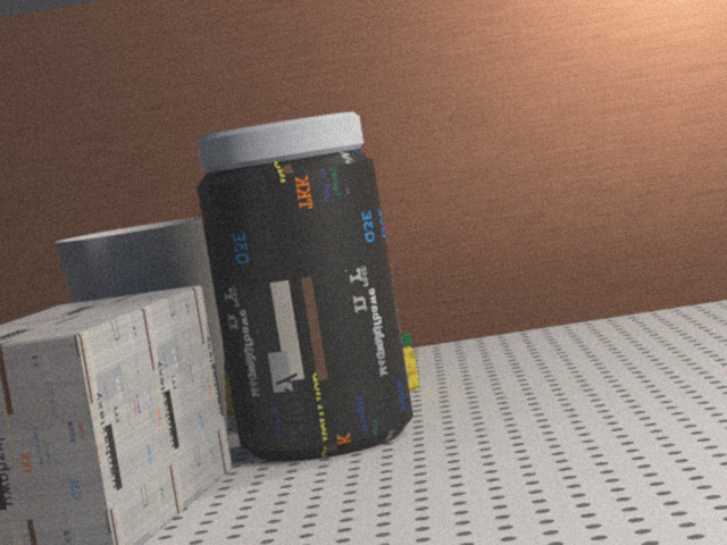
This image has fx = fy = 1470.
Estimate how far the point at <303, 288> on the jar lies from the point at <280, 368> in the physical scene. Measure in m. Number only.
0.033
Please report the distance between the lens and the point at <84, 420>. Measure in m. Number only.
0.463
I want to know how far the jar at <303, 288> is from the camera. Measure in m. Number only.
0.57
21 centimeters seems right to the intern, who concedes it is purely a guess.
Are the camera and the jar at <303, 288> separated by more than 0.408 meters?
Yes
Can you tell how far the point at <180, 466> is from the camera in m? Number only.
0.532
